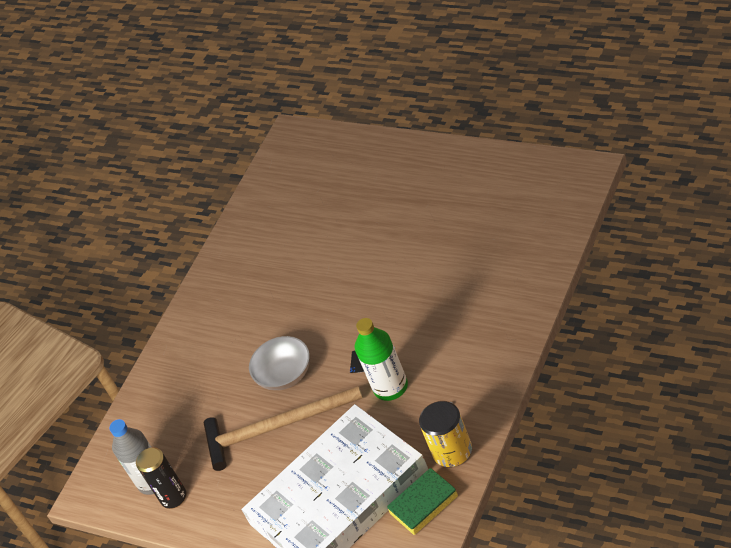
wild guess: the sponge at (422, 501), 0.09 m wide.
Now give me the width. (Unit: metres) 0.07
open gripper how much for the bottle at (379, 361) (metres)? 0.07
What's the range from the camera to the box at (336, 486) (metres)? 2.91
